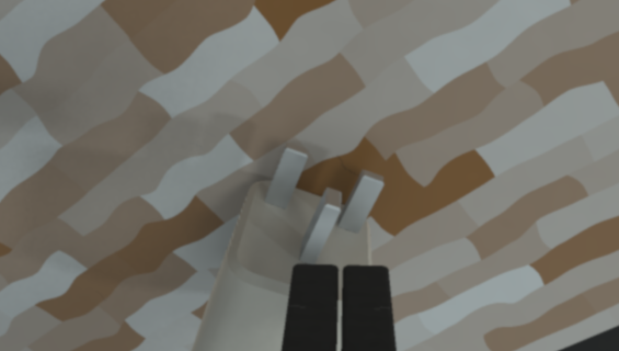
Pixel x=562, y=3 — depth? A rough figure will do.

~12 centimetres

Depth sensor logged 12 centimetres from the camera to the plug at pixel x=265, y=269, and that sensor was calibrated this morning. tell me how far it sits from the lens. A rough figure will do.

12 centimetres

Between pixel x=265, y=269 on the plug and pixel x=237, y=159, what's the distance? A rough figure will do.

~4 centimetres

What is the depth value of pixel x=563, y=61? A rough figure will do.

~13 centimetres

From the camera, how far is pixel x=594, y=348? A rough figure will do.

~18 centimetres

